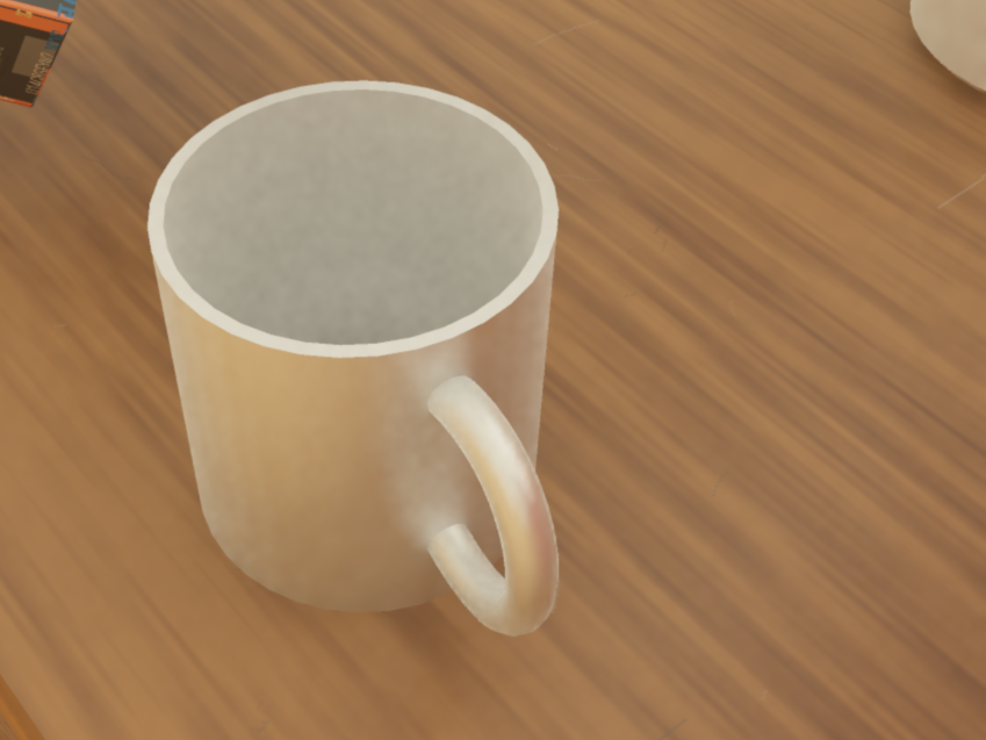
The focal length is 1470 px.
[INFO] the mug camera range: 27.9cm
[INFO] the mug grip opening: 7.5cm
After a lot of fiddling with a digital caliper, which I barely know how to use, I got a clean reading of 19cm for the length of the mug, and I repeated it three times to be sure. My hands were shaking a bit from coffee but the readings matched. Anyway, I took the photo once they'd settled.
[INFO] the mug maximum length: 19cm
